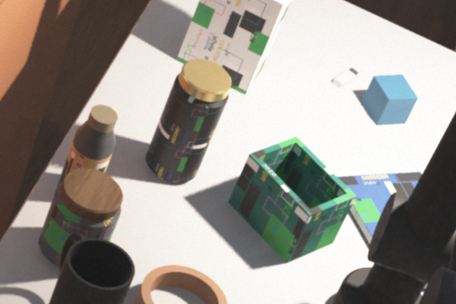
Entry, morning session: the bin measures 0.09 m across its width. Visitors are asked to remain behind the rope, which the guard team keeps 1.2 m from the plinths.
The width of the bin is 0.09 m.
